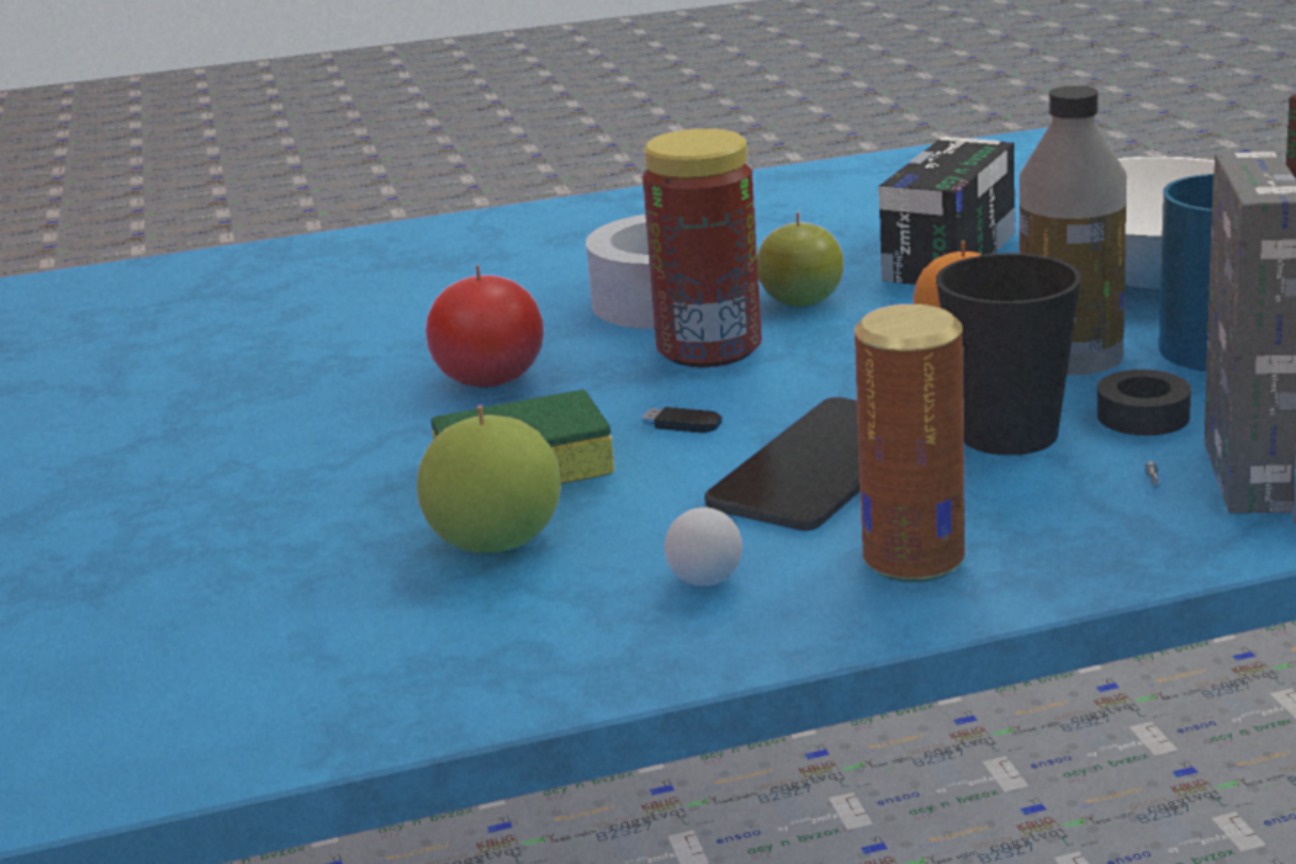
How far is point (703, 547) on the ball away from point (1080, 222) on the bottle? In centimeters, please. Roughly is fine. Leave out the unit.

35

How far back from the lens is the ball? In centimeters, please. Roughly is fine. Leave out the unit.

94

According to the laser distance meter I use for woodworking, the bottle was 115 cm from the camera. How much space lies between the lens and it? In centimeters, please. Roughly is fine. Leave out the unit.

115

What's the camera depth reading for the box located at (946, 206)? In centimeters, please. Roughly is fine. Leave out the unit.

132

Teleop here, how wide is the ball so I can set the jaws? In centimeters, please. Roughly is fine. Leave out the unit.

4

